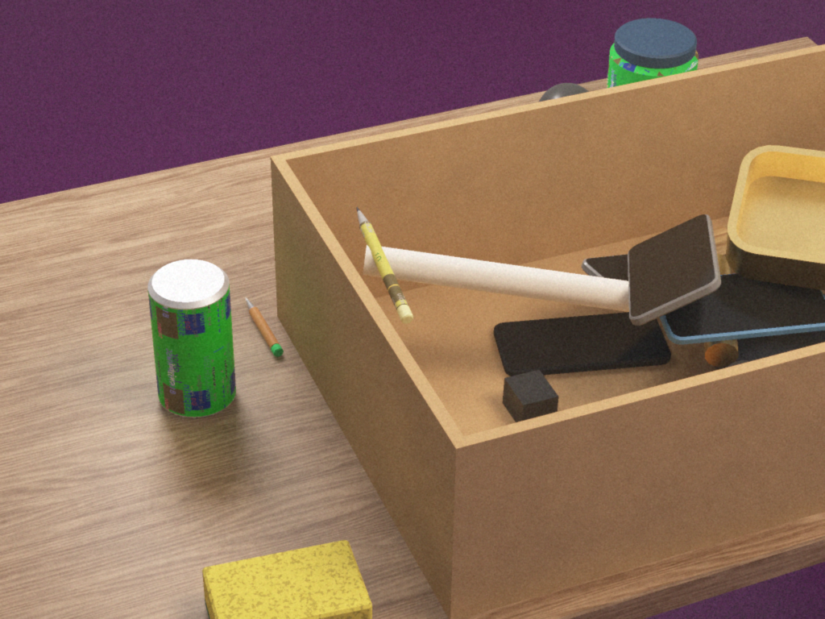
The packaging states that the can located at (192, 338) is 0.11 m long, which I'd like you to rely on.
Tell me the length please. It's 0.11 m long.
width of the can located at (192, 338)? 0.05 m
